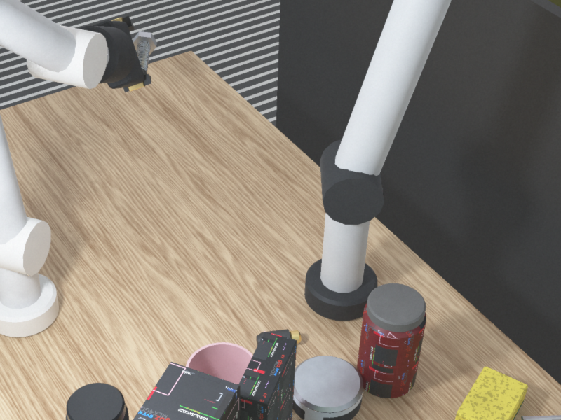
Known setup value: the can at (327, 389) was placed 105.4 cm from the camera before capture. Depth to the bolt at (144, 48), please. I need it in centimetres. 133.7 cm
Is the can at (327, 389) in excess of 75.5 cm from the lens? yep
